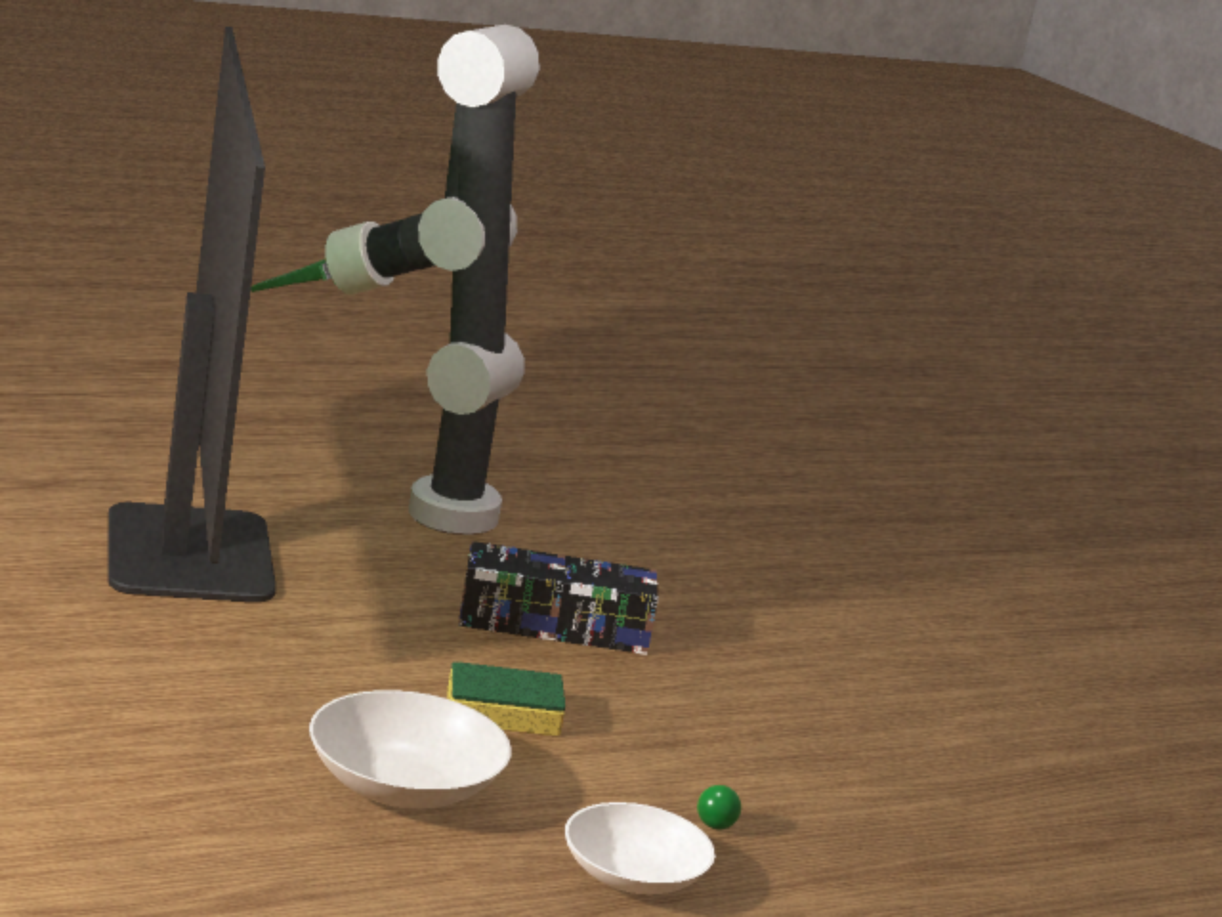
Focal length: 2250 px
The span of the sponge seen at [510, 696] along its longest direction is 0.11 m.
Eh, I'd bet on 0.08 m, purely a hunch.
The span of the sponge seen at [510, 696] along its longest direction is 0.11 m.
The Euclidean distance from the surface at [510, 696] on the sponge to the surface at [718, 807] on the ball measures 0.24 m.
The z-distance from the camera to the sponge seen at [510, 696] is 2.12 m.
